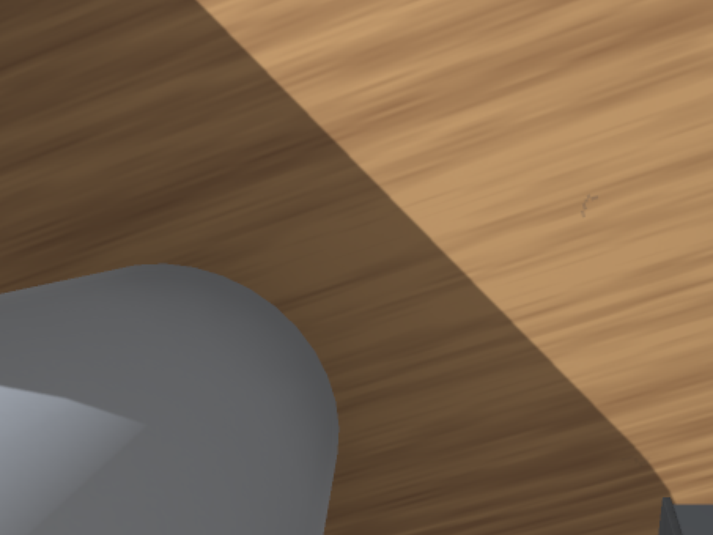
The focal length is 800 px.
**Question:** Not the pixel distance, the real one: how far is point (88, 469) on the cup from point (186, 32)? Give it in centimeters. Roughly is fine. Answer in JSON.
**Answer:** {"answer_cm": 9}

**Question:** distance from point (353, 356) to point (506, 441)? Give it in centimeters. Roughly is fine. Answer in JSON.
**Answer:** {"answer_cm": 3}

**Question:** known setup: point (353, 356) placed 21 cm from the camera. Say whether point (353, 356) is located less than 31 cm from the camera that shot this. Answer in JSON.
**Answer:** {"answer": true}

